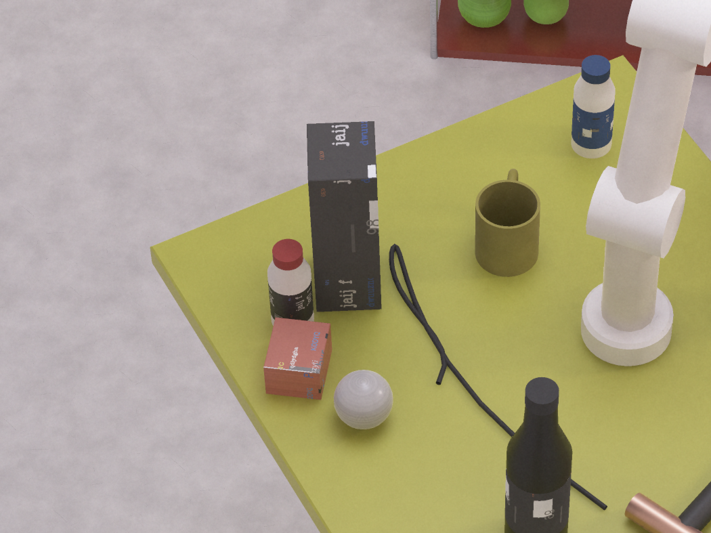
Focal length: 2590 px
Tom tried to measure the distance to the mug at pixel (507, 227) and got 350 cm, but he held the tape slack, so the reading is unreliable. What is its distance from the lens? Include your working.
True span ≈ 6.4 cm
Edge pixels: (475, 222), (539, 223)
Apparent span = √((539 - 475)² + (223 - 222)²) = 64 px
Depth = focal length × true span / apparent span = 2590 × 6.4 / 64 = 259.0 cm
